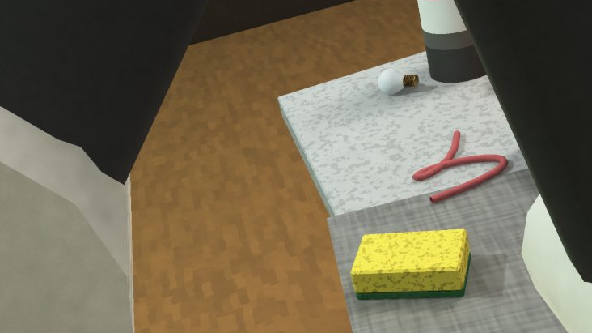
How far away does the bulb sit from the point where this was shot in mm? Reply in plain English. The camera is 1020 millimetres from the bulb.
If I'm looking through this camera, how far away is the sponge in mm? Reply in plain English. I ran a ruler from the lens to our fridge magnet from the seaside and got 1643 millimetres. About 700 millimetres.
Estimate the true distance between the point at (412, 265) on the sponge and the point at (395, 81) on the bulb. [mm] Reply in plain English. My estimate is 382 millimetres.
